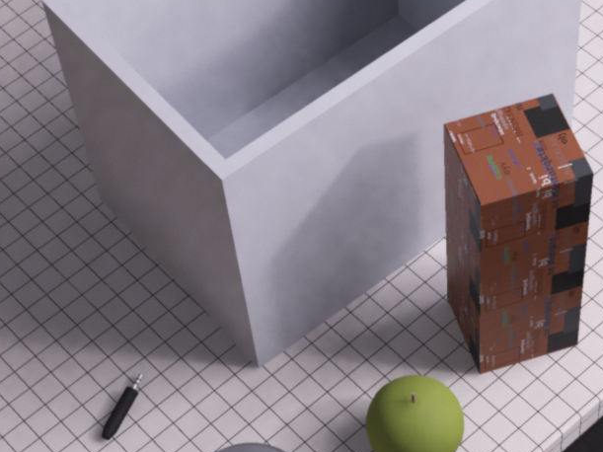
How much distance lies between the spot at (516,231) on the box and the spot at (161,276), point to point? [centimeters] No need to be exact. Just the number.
31
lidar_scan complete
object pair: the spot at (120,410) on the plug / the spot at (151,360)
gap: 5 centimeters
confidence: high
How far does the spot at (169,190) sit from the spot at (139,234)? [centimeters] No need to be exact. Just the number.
14
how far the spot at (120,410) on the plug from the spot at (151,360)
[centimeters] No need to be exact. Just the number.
5
